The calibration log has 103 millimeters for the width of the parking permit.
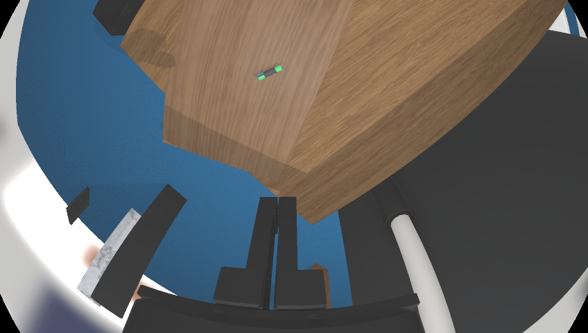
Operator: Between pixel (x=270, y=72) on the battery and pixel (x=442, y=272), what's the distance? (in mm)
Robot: 542 millimeters
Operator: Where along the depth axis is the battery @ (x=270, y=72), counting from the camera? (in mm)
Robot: Around 307 millimeters.
